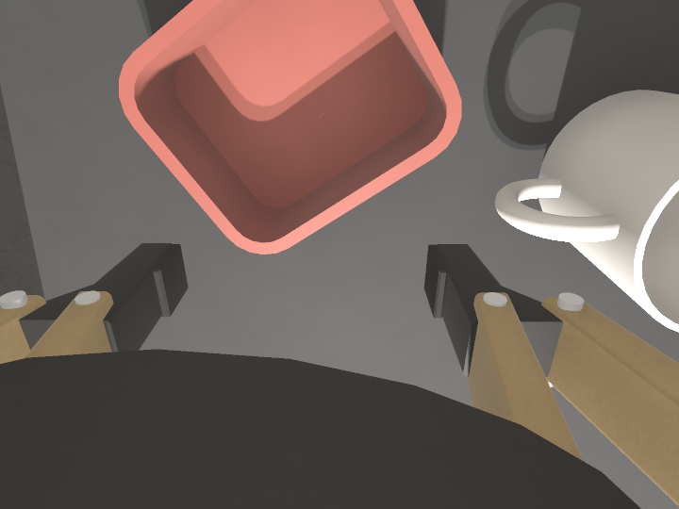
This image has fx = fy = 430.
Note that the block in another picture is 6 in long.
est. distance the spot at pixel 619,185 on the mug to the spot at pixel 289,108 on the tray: 6 in.
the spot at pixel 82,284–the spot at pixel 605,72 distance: 12 in.
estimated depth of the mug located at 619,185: 7 in.
